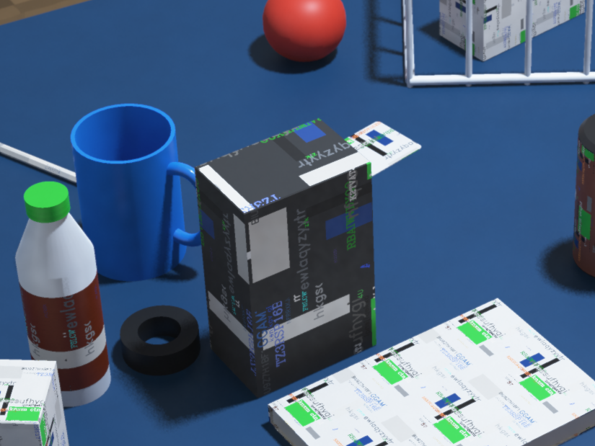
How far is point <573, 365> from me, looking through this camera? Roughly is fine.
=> 5 ft
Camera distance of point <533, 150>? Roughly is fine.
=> 6 ft
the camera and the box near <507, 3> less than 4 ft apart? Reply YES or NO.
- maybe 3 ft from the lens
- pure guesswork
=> NO
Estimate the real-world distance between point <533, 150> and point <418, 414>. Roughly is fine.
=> 1 ft
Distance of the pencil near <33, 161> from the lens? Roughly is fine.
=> 6 ft
